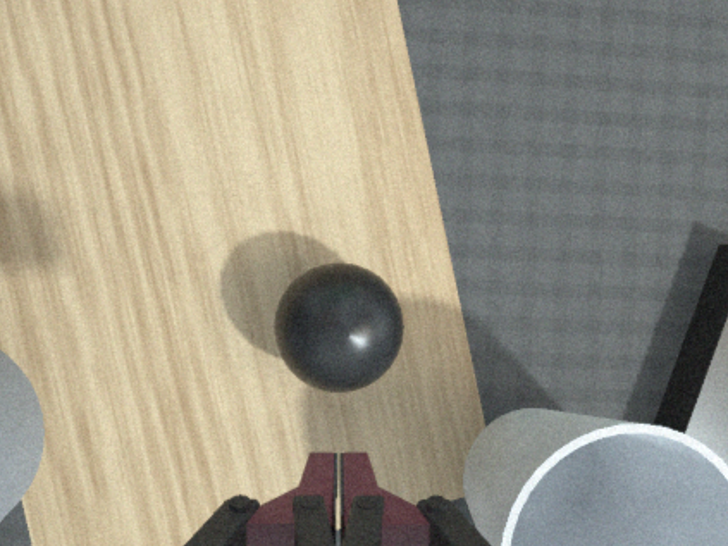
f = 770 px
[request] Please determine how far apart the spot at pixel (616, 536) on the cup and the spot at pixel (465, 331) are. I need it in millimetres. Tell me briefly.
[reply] Approximately 107 millimeters.
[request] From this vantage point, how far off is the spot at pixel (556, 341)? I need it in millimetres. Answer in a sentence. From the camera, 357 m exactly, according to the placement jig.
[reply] That 357 m doesn't fit this picture. I'd estimate 357 millimeters.
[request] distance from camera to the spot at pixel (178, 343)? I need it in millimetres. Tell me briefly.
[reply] 333 millimeters.
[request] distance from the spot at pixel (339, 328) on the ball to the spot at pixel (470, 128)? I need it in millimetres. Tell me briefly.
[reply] 120 millimeters or so.
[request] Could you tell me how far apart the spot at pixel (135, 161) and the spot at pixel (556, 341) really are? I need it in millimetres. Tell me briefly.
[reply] About 206 millimeters, straight-line.
